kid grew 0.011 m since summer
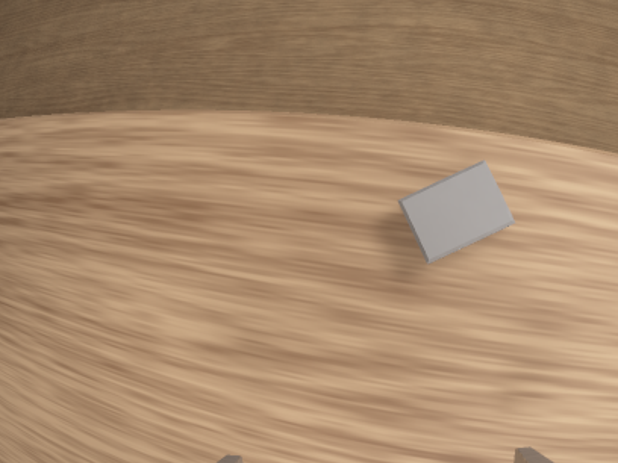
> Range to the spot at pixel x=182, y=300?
0.183 m
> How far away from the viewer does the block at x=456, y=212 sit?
0.138 m
